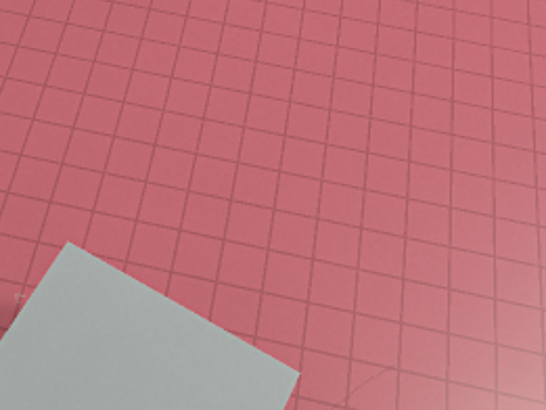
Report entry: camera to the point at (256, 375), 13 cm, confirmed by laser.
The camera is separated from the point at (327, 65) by 23 cm.
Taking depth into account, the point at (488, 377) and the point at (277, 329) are 6 cm apart.
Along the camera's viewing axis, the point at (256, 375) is 13 cm out.
